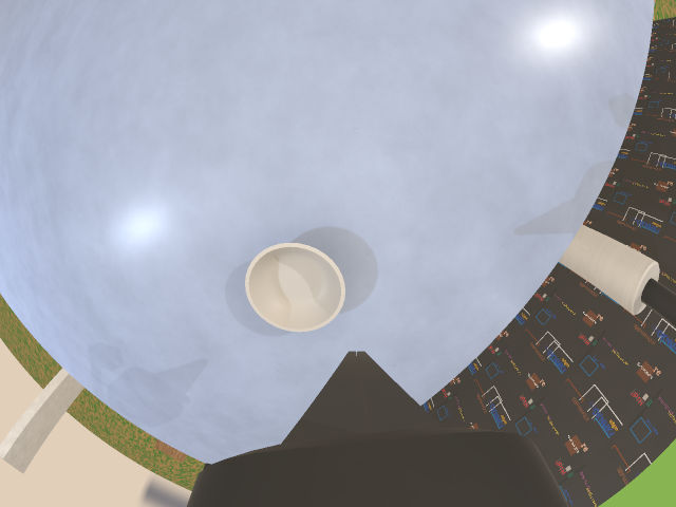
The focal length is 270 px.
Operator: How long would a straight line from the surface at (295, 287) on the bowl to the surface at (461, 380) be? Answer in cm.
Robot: 57.9
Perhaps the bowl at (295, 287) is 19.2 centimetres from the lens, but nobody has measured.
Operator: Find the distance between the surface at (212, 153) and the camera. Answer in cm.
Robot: 17.5
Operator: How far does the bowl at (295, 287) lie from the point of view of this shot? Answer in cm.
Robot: 21
